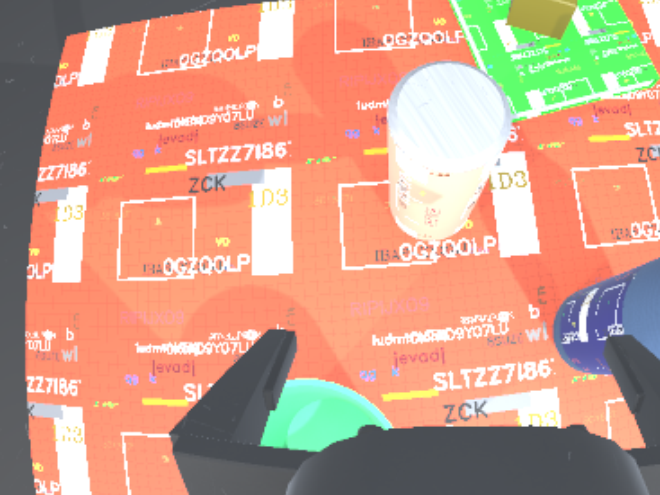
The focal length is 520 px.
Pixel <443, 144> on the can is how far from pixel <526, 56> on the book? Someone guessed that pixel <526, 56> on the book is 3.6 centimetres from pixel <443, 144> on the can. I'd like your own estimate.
Approximately 18.5 centimetres.
